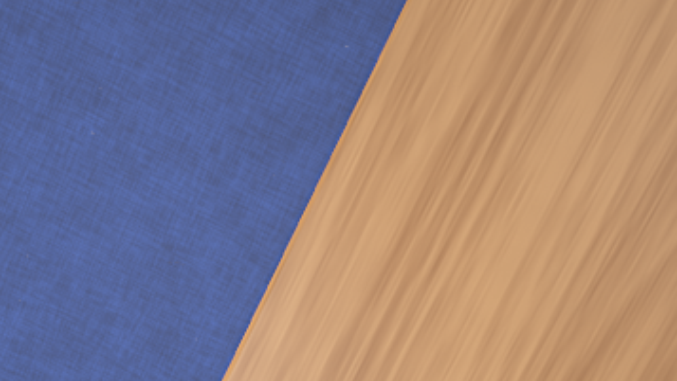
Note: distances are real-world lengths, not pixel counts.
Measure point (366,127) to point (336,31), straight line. 707 mm
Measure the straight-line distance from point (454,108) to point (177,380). 870 mm
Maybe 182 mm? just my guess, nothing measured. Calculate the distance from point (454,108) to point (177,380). 870 mm
